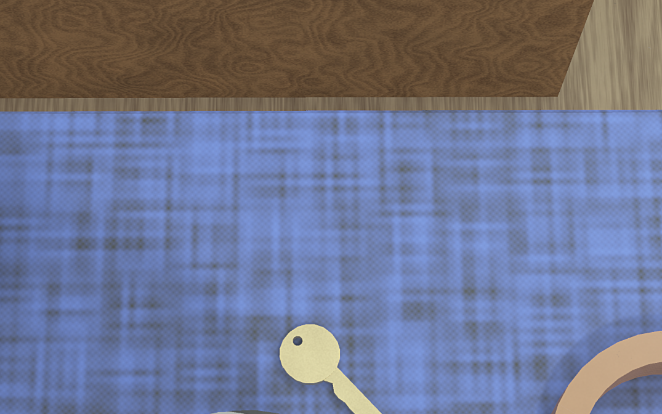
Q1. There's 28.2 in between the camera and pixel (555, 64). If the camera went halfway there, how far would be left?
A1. 14.1 in

